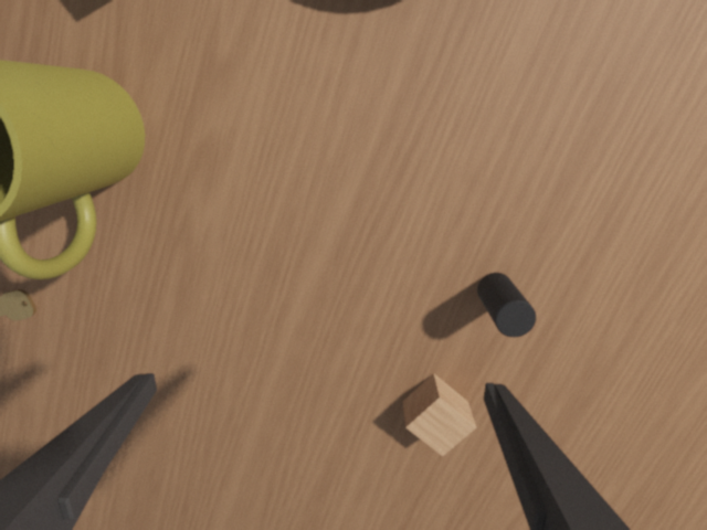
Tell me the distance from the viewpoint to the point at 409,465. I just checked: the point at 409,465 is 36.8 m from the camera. It looks closer to 36.8 centimeters, so I'd double-check that 36.8 m.
